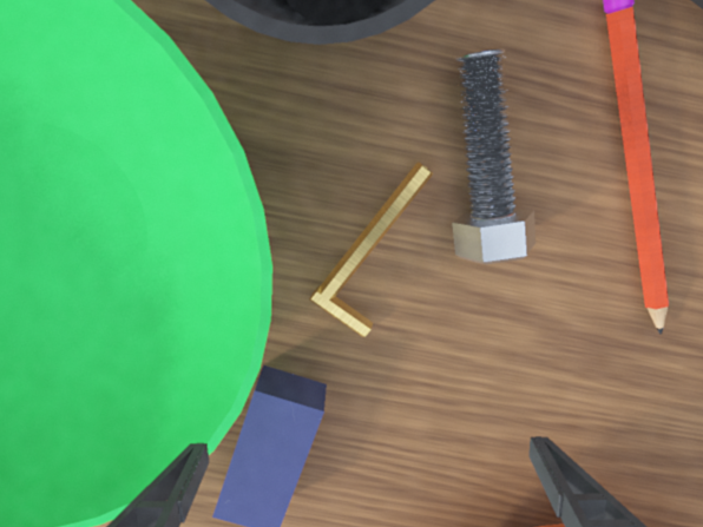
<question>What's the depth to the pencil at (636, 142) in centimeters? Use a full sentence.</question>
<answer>Seen from the camera, the pencil at (636, 142) lies at a depth of 18.5 centimeters.</answer>
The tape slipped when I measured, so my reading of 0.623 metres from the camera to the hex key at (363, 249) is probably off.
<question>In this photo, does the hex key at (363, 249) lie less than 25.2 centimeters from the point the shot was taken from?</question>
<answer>Yes</answer>
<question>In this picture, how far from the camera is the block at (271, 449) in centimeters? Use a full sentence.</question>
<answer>The depth of the block at (271, 449) is 20.9 centimeters.</answer>
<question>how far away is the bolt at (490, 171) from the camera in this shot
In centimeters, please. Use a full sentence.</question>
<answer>The bolt at (490, 171) is at a depth of 17.9 centimeters.</answer>
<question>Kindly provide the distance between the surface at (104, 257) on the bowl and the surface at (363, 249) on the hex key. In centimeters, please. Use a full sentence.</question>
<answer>A string stretched from the surface at (104, 257) on the bowl to the surface at (363, 249) on the hex key would measure 9.7 centimeters.</answer>
